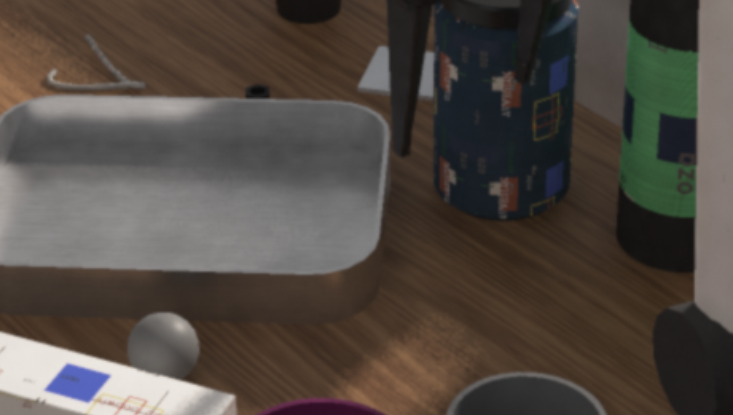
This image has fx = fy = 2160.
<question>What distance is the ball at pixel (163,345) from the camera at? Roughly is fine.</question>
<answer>118 cm</answer>
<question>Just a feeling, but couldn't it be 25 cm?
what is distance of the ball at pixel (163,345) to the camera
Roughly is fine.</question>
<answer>118 cm</answer>
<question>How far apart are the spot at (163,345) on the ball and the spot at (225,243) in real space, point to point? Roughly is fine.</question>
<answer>14 cm</answer>
